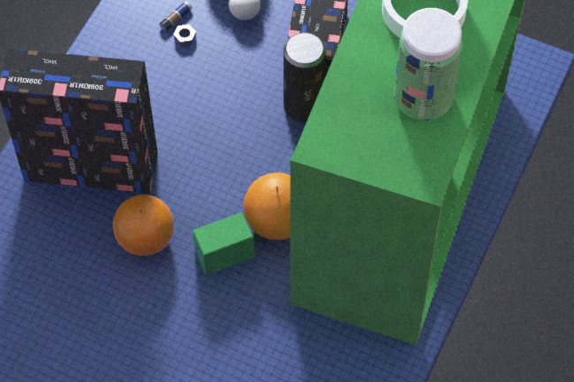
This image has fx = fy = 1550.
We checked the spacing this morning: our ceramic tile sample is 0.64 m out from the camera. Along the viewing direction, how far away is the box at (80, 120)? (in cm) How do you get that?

Physical size ≈ 18.0 cm
Edges: (5, 114), (153, 128)
Size in the image = √((153 - 5)² + (128 - 114)²) = 149 px
Distance = focal length × physical size / size in the image = 1550 × 18.0 / 149 = 187.2 cm
